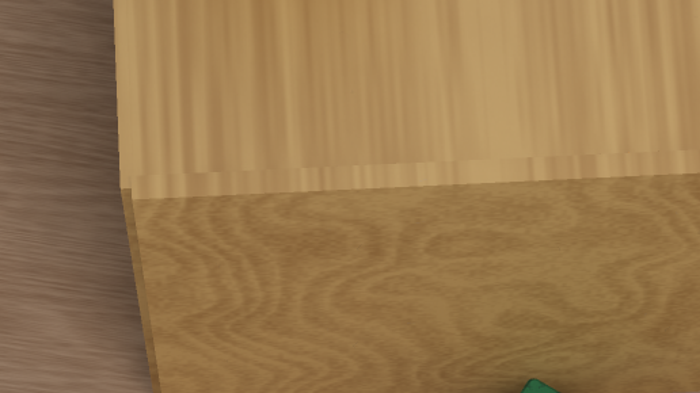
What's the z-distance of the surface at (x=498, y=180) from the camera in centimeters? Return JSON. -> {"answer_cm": 111}
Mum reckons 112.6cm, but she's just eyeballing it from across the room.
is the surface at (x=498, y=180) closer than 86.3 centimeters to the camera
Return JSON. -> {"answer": false}
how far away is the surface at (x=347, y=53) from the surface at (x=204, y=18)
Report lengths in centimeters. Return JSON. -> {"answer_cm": 4.7}
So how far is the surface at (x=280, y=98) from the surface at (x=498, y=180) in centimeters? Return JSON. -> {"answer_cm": 7.5}
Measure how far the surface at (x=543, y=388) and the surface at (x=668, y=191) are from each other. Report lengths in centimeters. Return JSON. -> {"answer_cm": 21}
